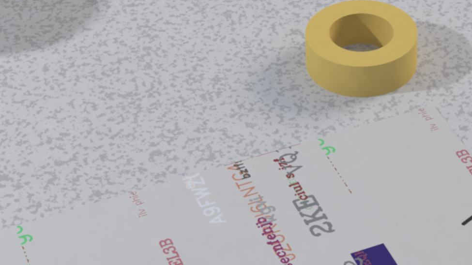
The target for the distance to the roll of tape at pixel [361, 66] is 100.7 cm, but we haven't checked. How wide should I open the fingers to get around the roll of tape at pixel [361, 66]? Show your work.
Depth ≈ 73.2 cm
Edges: (305, 48), (417, 48)
Size in the image = 417 - 305 = 112 px
Focal length ≈ 1500 px
Physical size = depth · size in the image / focal length = 73.2 · 112 / 1500 = 5.5 cm
